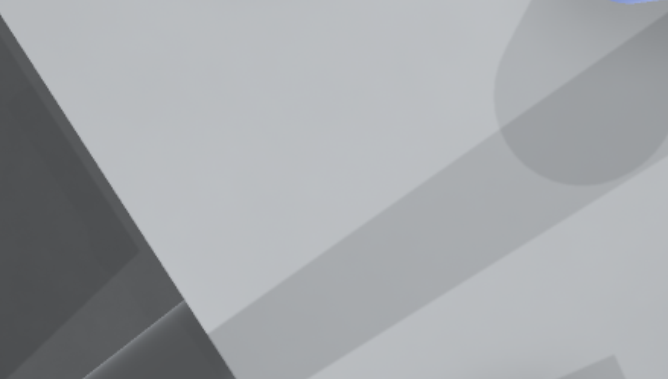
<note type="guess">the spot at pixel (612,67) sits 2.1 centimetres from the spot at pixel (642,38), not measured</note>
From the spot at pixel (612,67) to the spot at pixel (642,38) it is 2 centimetres.
